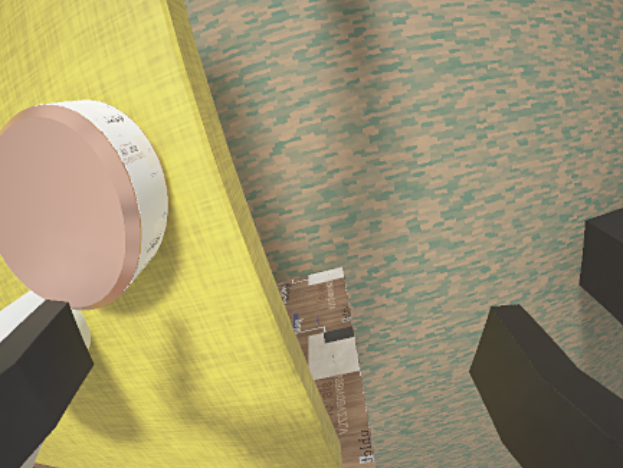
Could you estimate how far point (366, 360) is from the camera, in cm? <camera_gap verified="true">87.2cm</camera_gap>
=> 87.2cm
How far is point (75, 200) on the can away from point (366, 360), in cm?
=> 88.8cm
